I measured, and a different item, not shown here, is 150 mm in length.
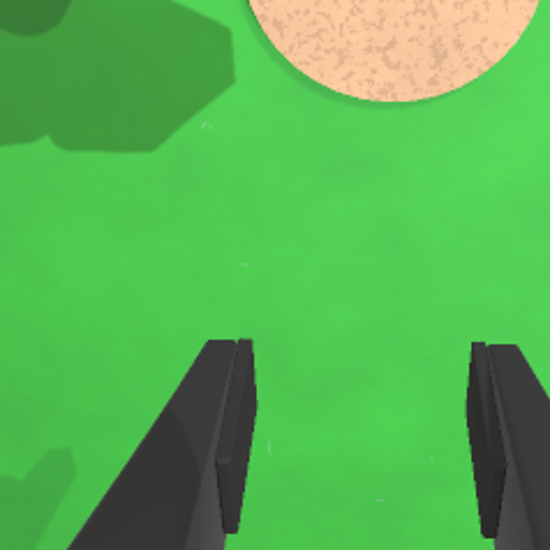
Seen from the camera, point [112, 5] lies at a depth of 257 mm.
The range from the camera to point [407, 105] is 263 mm.
